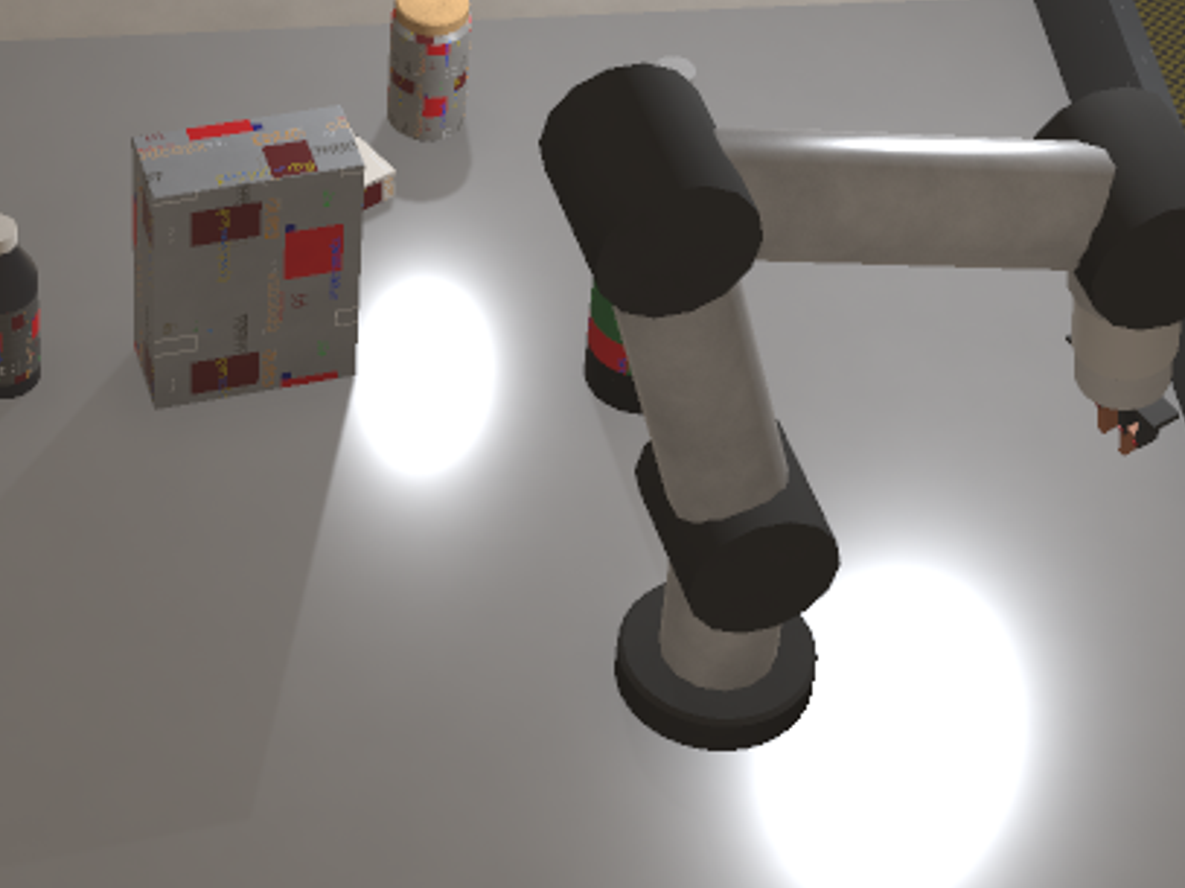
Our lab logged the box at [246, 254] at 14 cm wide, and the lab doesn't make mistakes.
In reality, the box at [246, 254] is 14 cm wide.
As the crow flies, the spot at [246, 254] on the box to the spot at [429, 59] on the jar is 27 cm.
